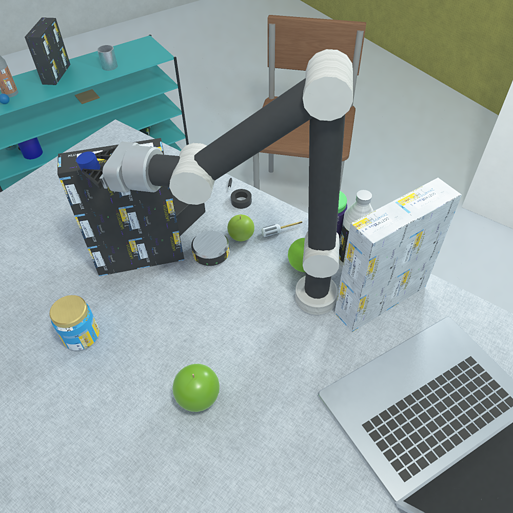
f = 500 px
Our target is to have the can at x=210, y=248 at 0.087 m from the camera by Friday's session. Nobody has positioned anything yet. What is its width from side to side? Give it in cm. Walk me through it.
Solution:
Distance ~ 112.2 cm
Edge pixels: (191, 248), (229, 248)
Size in the image = 229 - 191 = 38 px
Physical size = distance * size in the image / focal length = 112.2 * 38 / 500 = 8.5 cm
